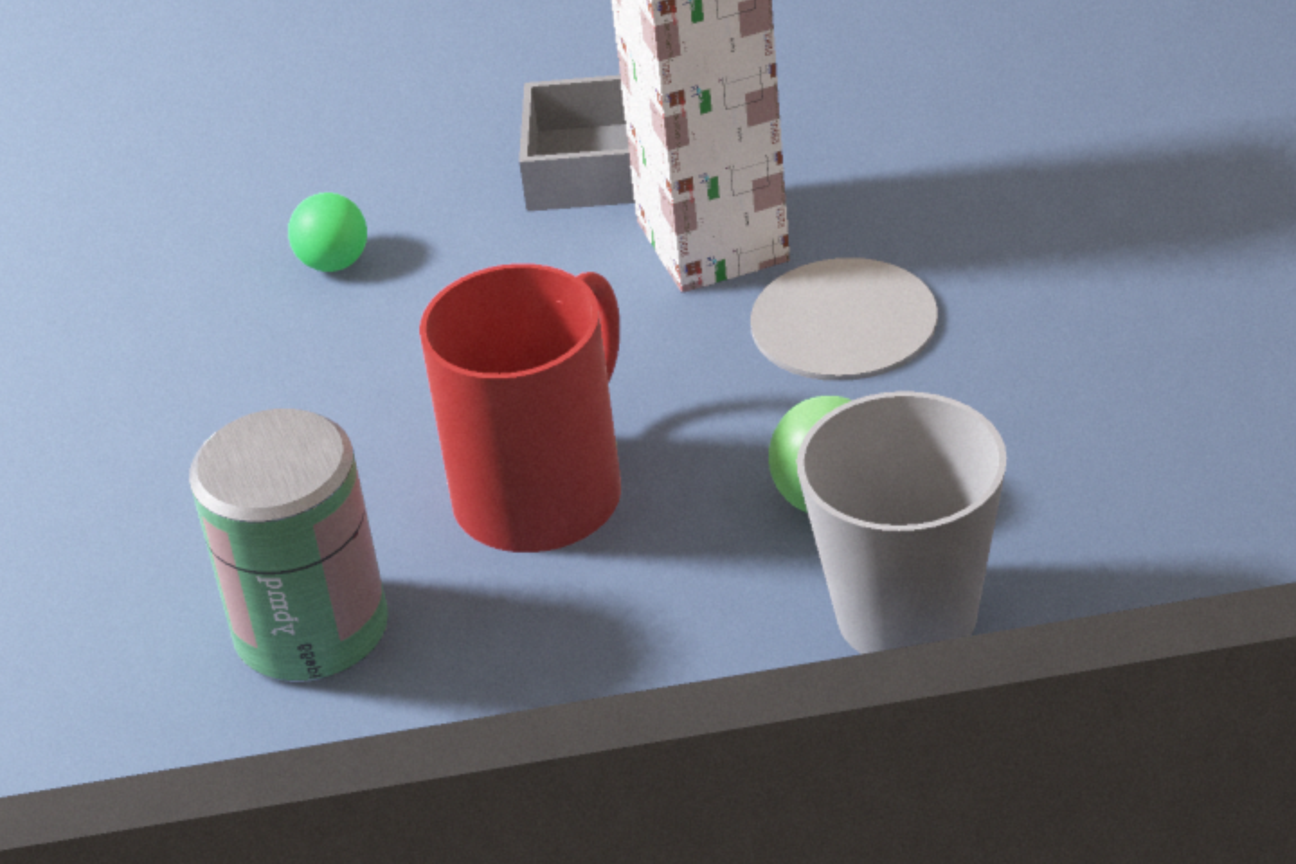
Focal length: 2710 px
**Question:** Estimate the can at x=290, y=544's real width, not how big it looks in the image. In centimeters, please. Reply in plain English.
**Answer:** Something like 7.1 cm.

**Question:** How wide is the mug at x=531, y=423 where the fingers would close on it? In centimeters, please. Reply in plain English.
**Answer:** Roughly 8.2 cm.

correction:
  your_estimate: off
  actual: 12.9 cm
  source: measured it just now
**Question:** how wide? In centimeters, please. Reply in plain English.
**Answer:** The answer is 12.9 cm.

